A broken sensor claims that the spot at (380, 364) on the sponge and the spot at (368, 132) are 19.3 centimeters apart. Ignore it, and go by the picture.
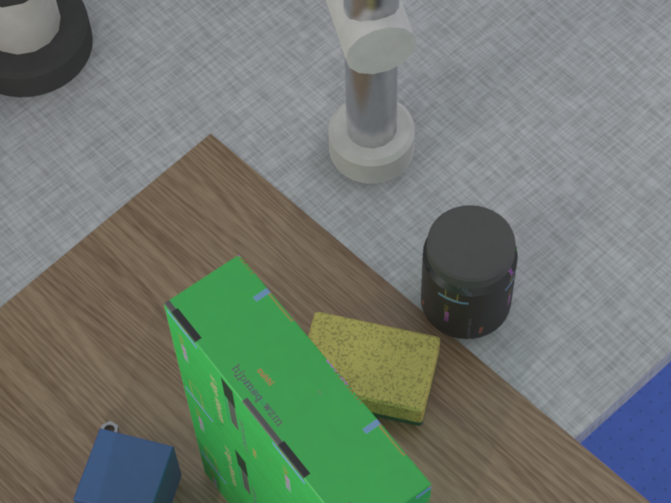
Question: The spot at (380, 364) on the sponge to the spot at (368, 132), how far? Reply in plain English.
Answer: About 20 centimeters, straight-line.

